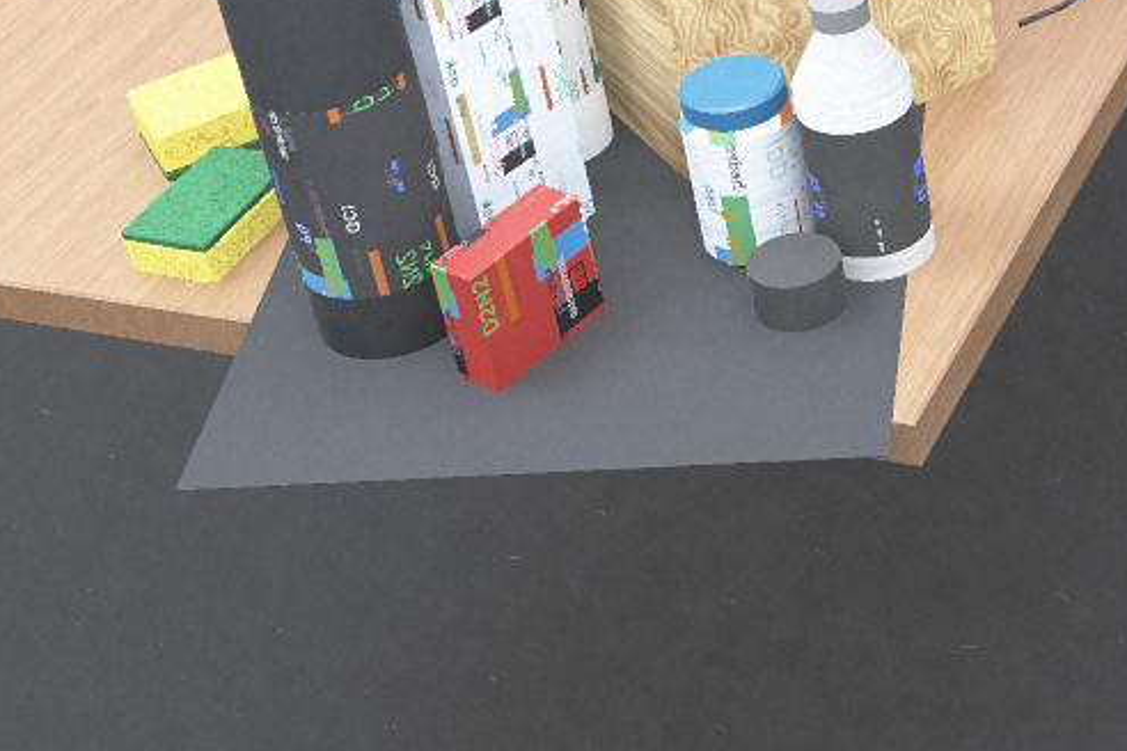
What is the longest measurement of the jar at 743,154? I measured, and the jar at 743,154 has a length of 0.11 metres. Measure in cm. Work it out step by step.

Physical size = 11.0 cm (your figure)
Answer: 11.0 cm
